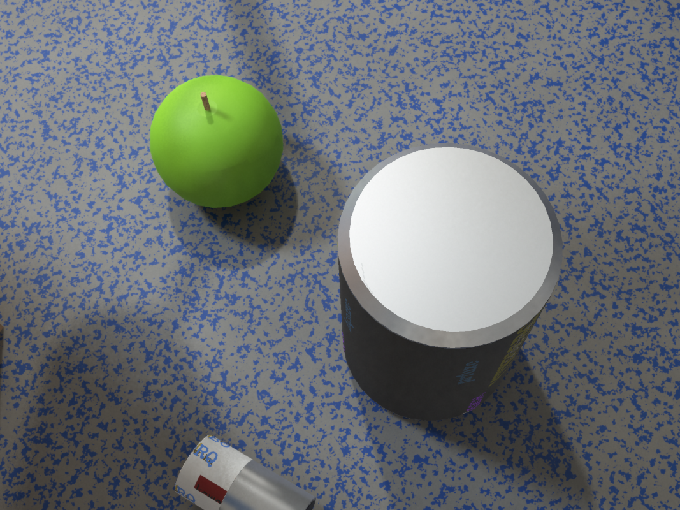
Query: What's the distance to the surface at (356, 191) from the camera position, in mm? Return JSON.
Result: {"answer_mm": 285}
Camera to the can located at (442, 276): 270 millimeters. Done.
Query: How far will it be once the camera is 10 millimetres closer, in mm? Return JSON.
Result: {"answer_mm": 260}
